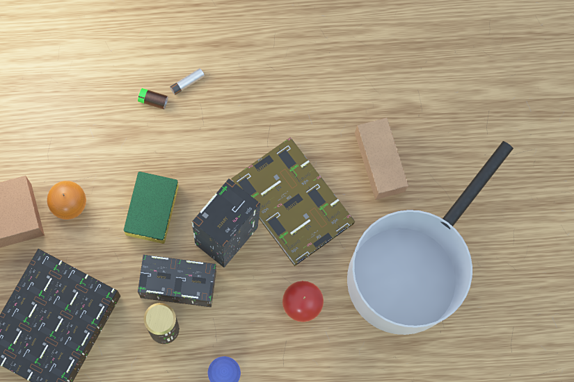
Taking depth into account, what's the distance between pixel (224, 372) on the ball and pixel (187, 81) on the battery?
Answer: Around 0.54m
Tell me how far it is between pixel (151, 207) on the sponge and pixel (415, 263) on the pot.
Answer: Around 0.48m
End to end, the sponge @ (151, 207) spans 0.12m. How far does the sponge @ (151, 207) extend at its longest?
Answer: 0.12m
